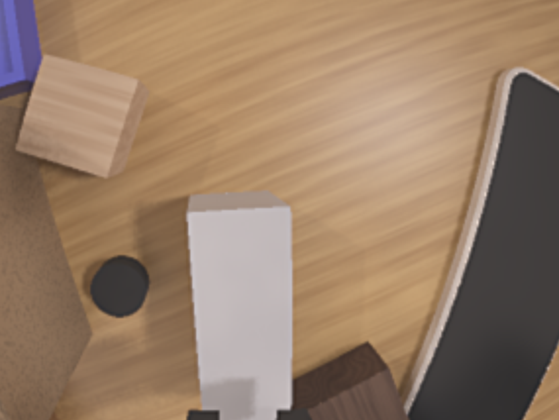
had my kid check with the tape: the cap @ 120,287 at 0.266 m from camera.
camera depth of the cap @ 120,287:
0.266 m
